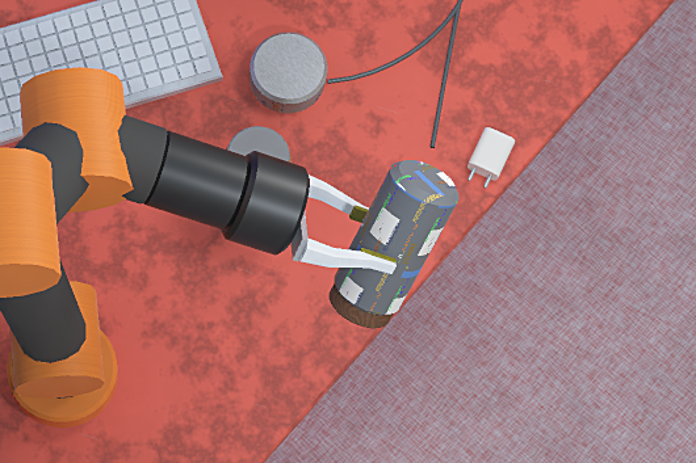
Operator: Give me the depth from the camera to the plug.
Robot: 6.5 feet.
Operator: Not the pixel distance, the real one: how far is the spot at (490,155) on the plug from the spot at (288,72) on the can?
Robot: 0.8 feet.
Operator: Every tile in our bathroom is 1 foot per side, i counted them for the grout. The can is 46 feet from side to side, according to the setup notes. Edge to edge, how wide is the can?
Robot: That 46 feet doesn't fit this picture. I'd estimate 0.3 feet.
